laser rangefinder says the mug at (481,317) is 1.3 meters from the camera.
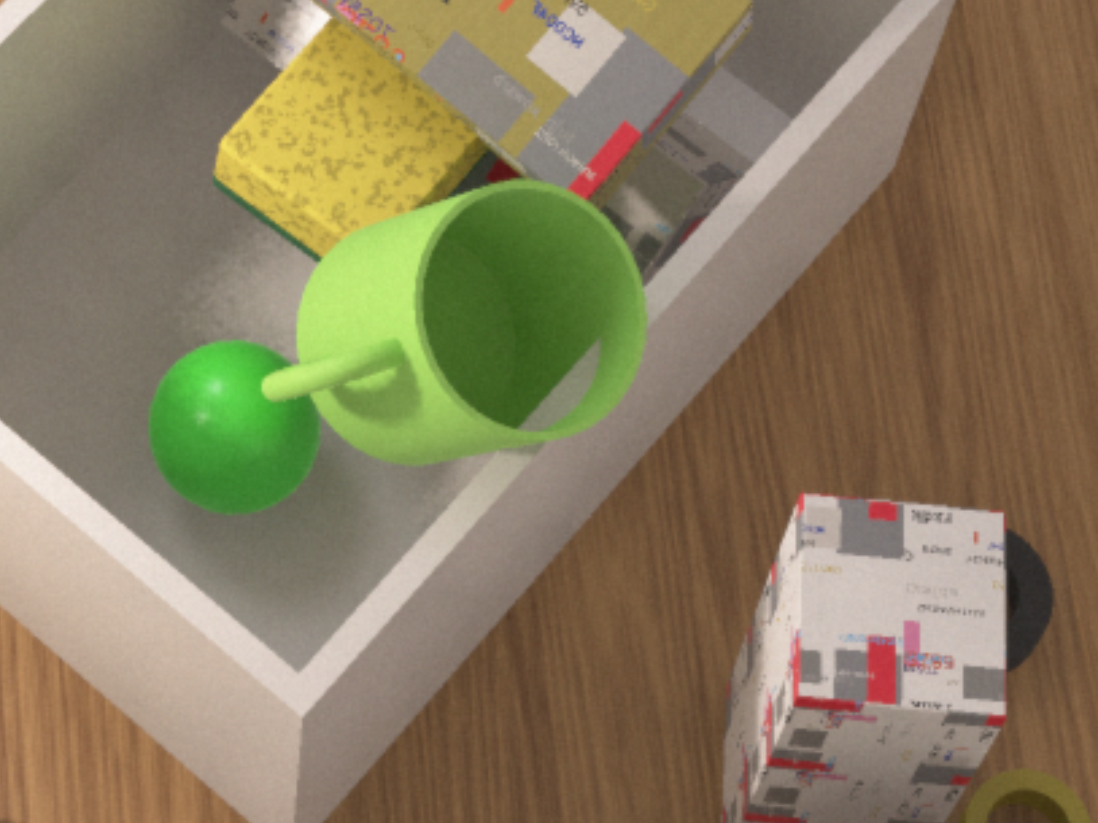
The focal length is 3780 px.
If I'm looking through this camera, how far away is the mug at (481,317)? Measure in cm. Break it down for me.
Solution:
Distance from the camera ~ 130.0 cm (from the question)
Answer: 130.0 cm
